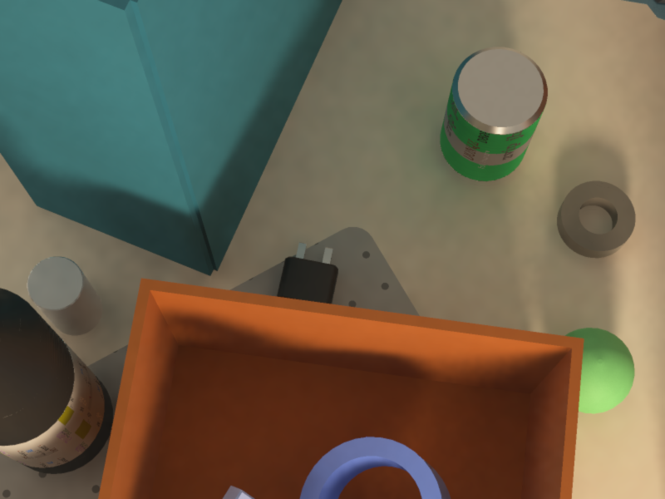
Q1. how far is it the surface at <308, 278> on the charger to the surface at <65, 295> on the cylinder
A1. ~193 mm

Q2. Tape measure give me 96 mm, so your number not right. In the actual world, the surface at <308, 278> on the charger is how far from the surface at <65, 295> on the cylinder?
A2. 96 mm

